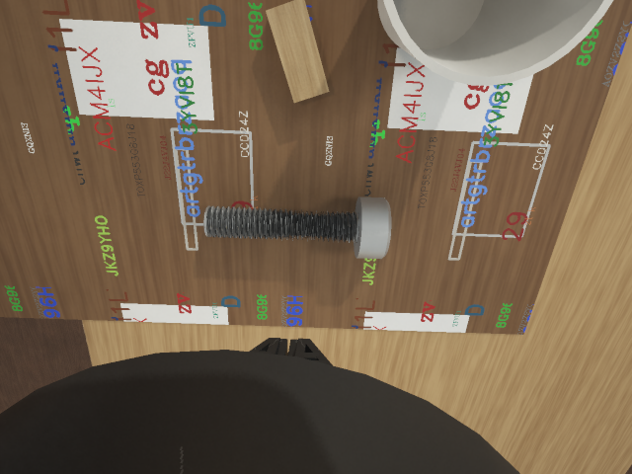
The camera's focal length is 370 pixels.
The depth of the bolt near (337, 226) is 220 mm.
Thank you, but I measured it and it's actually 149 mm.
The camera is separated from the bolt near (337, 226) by 149 mm.
